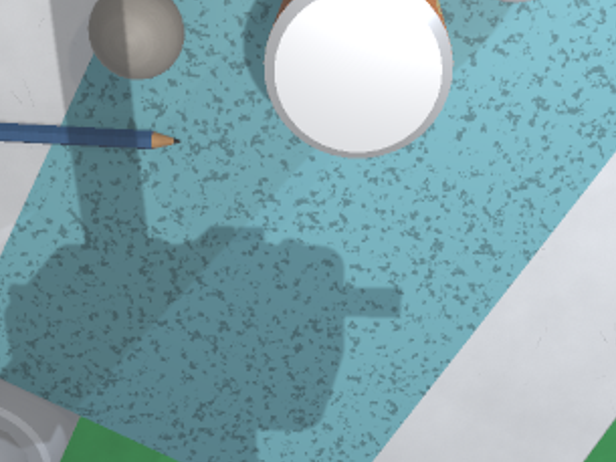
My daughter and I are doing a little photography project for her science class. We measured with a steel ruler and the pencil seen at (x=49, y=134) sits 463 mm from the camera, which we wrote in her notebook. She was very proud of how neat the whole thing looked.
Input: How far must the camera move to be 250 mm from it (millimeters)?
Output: 213 mm
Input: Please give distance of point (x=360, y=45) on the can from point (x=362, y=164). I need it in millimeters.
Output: approx. 154 mm
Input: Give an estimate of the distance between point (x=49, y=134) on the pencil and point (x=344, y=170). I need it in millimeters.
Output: approx. 147 mm
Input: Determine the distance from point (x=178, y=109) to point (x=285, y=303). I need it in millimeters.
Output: approx. 121 mm
